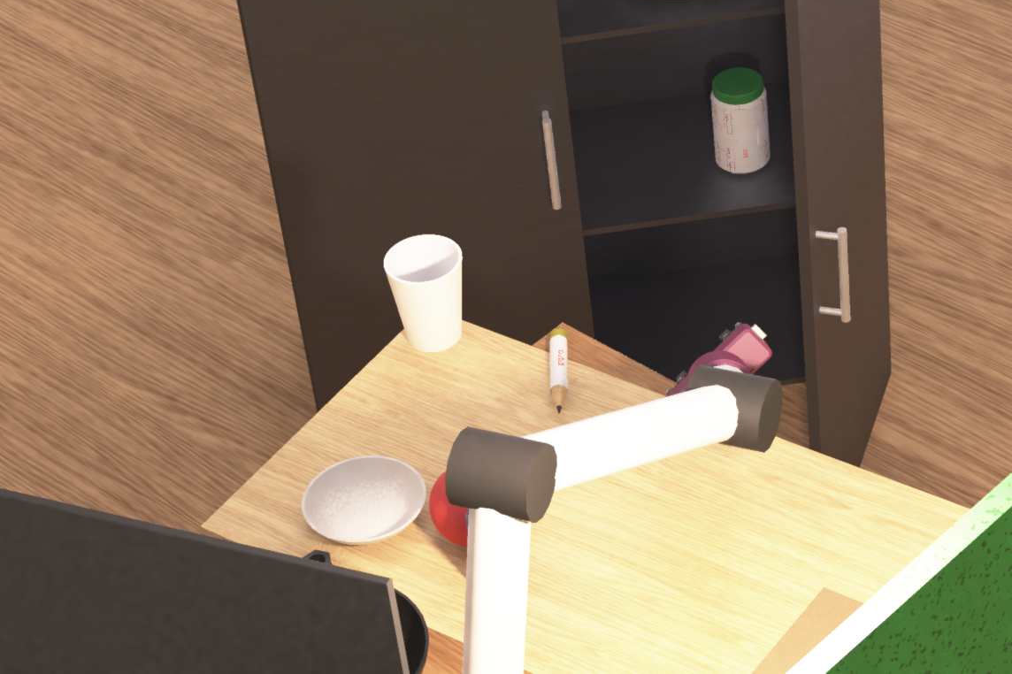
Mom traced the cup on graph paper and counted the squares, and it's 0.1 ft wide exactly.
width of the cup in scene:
0.1 ft
